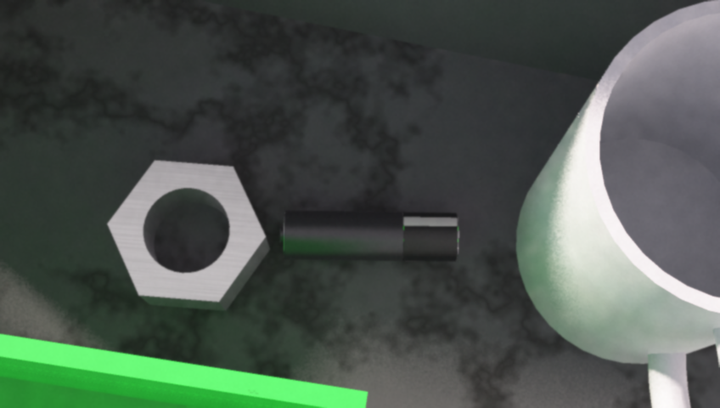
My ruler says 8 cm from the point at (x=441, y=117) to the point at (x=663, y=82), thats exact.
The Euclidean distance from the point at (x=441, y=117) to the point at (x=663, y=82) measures 8 cm.
